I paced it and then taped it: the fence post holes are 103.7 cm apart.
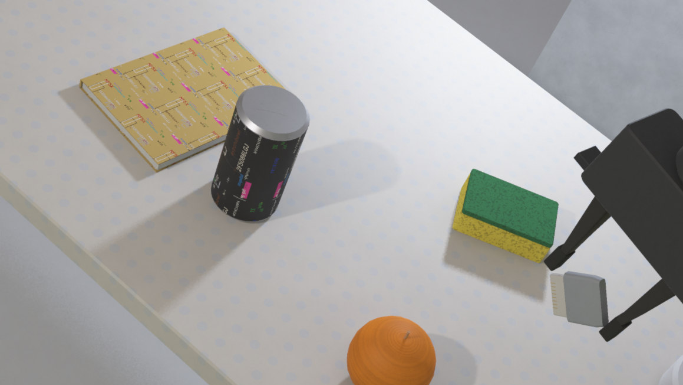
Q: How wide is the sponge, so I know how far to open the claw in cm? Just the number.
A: 7
